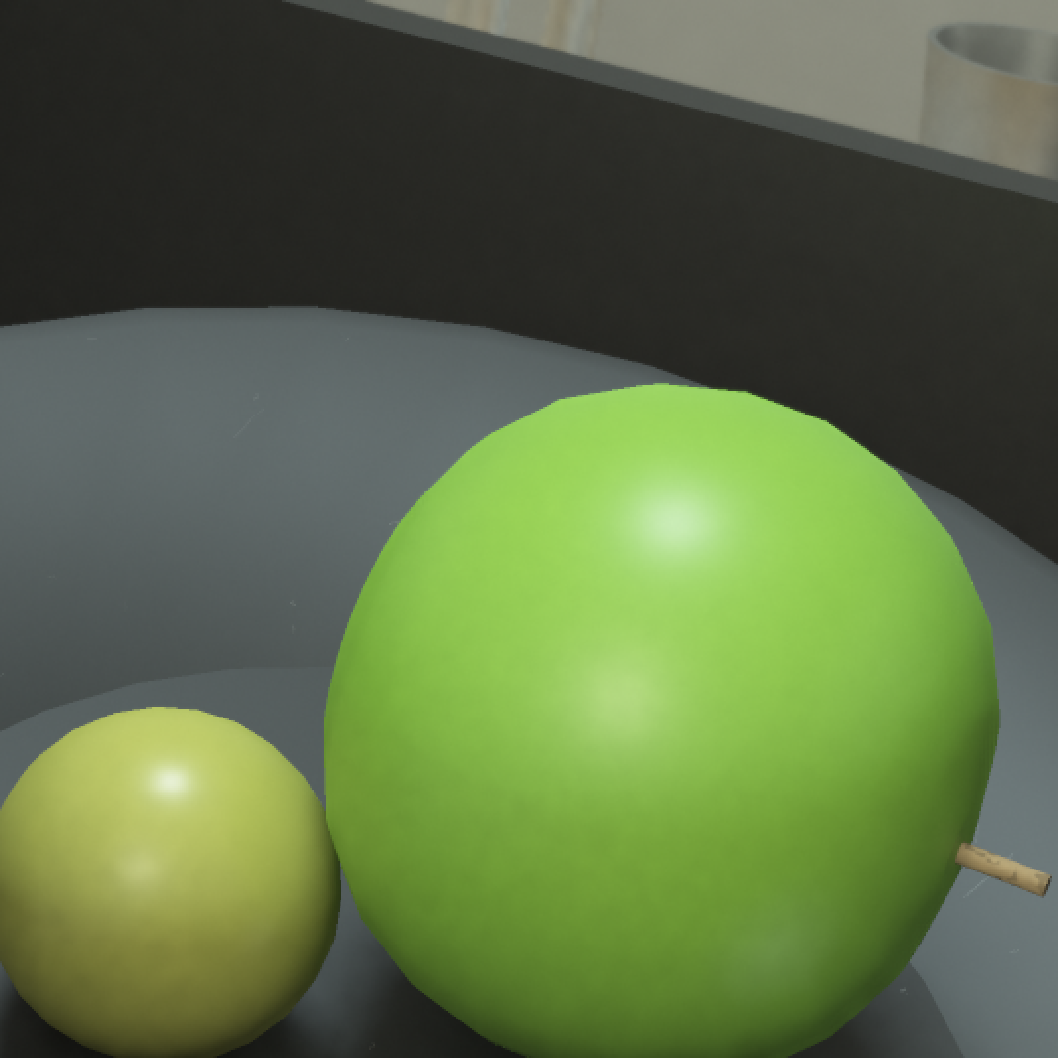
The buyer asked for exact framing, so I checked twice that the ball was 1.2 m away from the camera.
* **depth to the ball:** 1.2 m.
